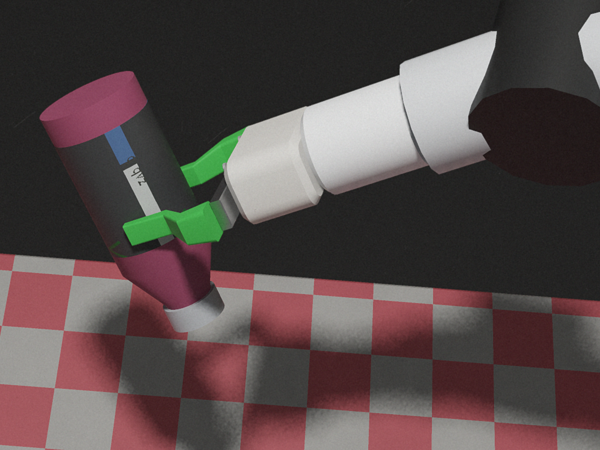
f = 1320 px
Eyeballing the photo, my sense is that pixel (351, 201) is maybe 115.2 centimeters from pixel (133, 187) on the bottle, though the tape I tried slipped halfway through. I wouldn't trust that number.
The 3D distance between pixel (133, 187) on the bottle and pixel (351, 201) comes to 139.1 centimeters.
